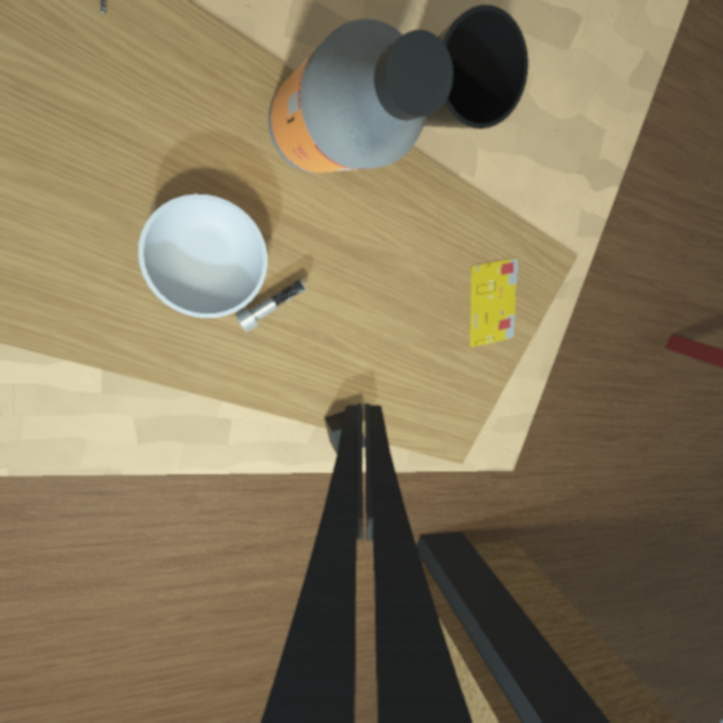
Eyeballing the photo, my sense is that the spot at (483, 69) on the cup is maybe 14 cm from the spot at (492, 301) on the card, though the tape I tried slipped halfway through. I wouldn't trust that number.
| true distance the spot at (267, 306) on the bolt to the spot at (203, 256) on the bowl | 6.2 cm. |
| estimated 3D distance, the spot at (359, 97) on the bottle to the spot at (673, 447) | 237.4 cm. |
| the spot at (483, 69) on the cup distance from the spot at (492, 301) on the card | 20.5 cm. |
